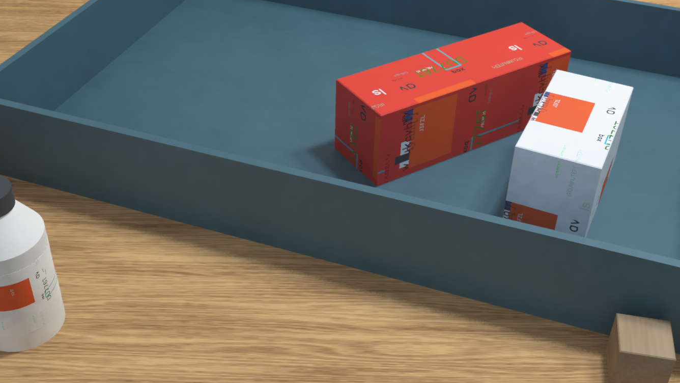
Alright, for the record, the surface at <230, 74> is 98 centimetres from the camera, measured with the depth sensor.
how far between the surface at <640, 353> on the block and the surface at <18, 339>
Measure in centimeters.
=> 44.9 centimetres
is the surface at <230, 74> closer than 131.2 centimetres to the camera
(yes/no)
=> yes
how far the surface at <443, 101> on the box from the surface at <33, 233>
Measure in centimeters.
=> 38.1 centimetres
